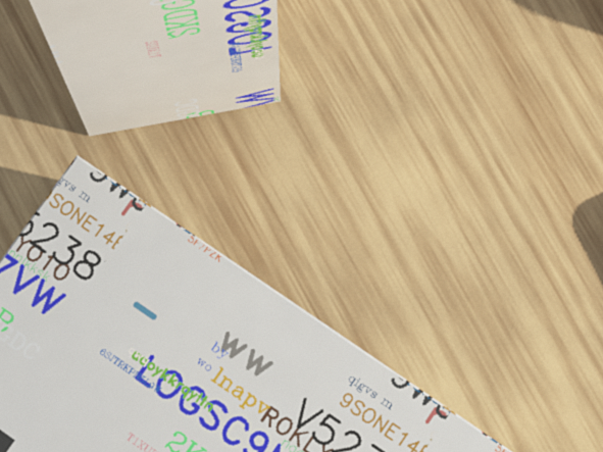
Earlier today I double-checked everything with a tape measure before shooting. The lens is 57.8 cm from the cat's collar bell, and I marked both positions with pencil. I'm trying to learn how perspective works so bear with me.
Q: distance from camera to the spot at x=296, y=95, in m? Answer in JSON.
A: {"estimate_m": 0.782}
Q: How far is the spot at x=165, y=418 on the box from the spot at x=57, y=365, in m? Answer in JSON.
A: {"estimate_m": 0.044}
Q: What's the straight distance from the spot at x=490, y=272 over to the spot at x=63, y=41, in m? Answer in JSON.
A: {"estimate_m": 0.21}
